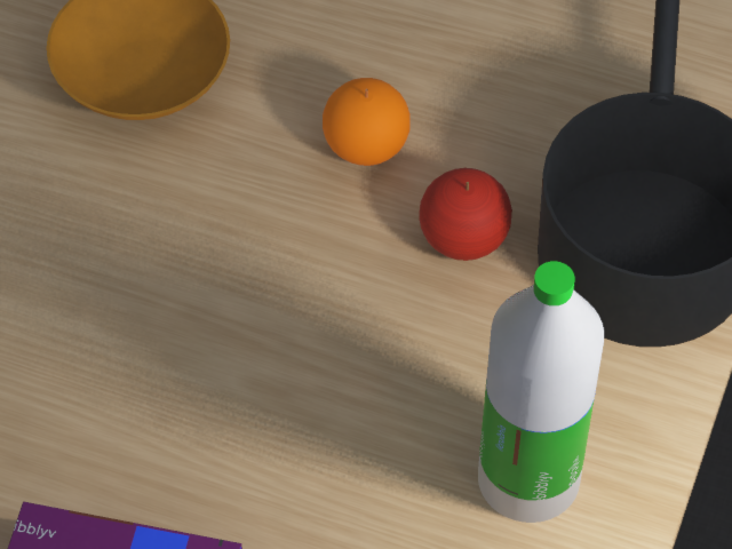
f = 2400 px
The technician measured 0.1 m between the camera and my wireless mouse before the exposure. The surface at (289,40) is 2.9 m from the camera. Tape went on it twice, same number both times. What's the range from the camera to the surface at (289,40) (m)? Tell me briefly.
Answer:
2.9 m, as you mentioned.
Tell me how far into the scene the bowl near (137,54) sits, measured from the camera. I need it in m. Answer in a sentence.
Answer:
It's 2.88 m away.
